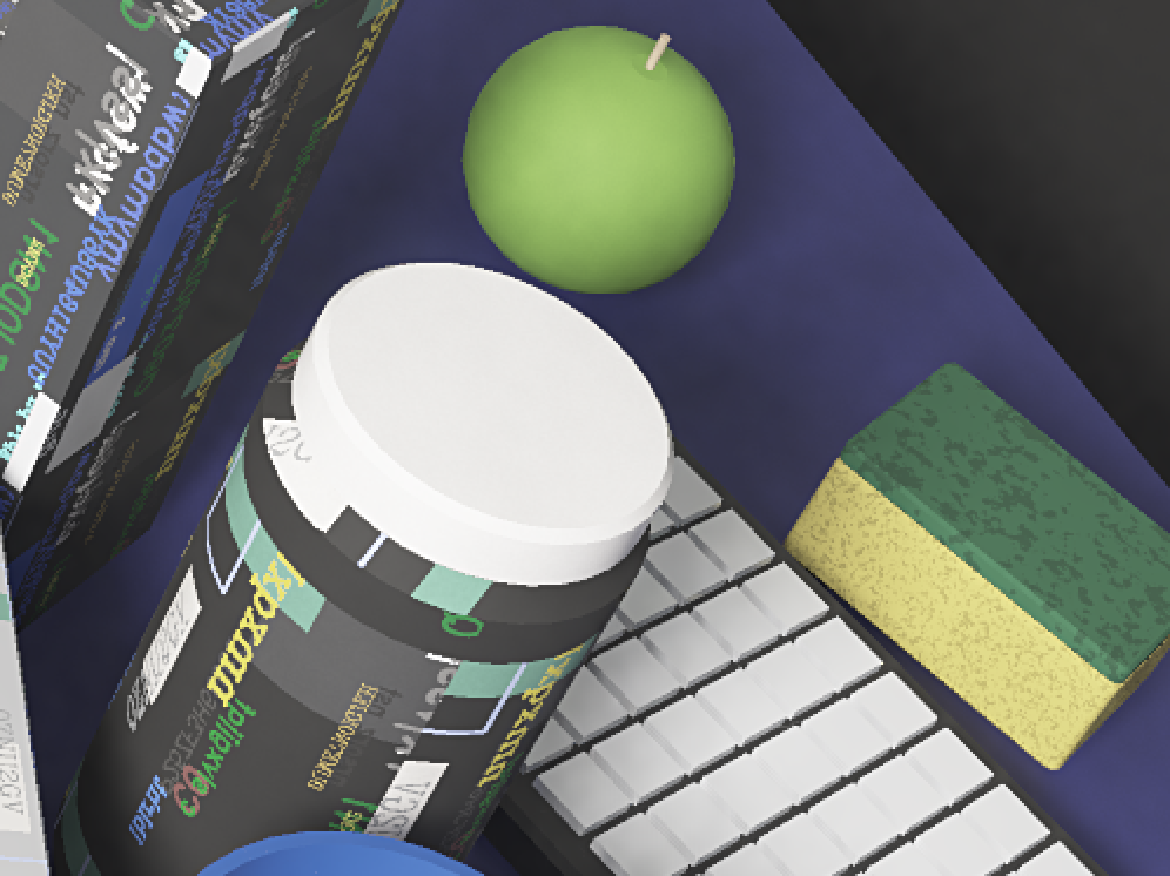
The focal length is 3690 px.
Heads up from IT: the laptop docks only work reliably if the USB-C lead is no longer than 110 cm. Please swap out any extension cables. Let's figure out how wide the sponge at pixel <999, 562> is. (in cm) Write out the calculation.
Depth ≈ 89.1 cm
Edges: (852, 439), (1144, 680)
Size in the image = √((1144 − 852)² + (680 − 439)²) = 379 px
Physical size = depth × size in the image / focal length = 89.1 × 379 / 3690 = 9.2 cm
